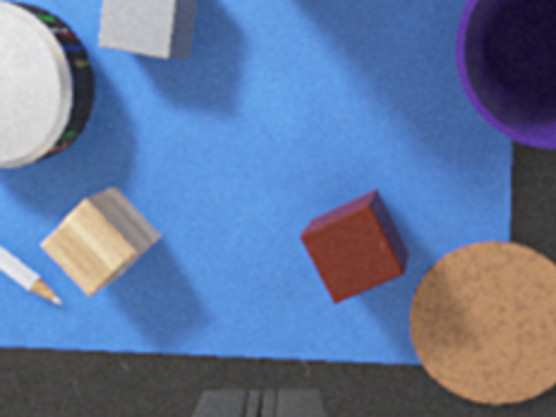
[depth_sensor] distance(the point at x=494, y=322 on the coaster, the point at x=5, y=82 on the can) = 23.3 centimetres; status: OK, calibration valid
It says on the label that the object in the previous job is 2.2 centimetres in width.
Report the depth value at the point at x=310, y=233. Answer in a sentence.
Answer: The z-distance from the camera to the point at x=310, y=233 is 31.1 centimetres.
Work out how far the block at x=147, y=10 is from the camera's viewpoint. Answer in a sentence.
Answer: Measured from the camera, the block at x=147, y=10 is 31.2 centimetres away.
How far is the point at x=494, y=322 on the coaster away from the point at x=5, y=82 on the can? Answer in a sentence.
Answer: The 3D distance between the point at x=494, y=322 on the coaster and the point at x=5, y=82 on the can comes to 23.3 centimetres.
